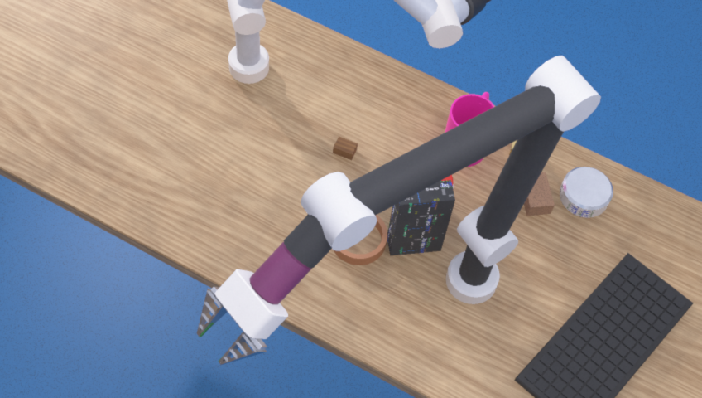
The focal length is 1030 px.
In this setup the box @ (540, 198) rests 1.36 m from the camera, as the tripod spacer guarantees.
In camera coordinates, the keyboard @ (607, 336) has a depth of 1.28 m.
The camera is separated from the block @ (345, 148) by 1.39 m.
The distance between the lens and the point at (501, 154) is 1.42 m.
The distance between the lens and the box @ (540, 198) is 1.36 m.
